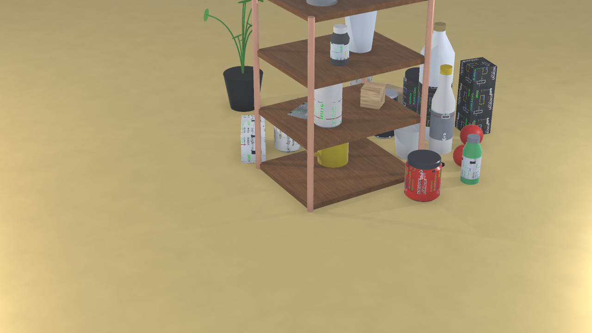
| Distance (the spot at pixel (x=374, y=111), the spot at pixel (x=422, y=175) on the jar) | 0.21 meters. |
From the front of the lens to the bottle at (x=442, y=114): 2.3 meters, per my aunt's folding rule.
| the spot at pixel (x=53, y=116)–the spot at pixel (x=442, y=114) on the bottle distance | 1.09 meters. |
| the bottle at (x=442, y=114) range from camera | 2.3 meters. |
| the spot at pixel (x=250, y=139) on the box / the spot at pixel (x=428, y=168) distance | 0.46 meters. |
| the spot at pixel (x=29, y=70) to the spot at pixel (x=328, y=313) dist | 1.56 meters. |
